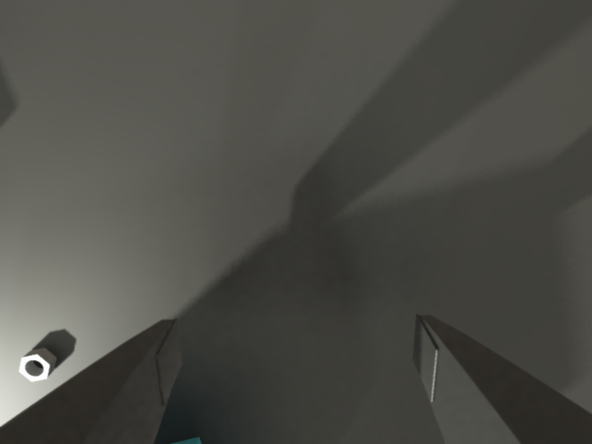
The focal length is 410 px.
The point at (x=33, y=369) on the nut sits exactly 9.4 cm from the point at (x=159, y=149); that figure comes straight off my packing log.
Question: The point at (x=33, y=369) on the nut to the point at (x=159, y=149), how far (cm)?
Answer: 9.4

